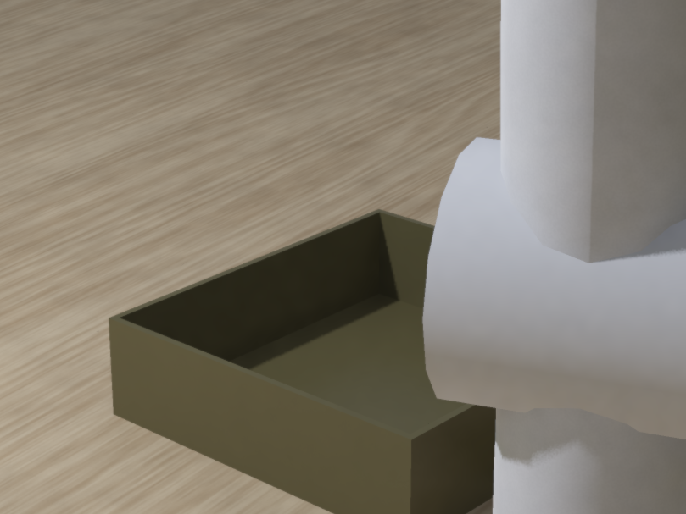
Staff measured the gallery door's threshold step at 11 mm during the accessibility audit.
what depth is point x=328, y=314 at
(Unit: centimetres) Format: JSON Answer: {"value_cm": 111.7}
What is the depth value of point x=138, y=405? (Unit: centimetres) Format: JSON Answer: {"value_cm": 98.2}
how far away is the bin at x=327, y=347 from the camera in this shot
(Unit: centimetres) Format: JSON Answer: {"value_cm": 107.5}
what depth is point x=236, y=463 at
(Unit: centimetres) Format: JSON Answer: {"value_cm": 94}
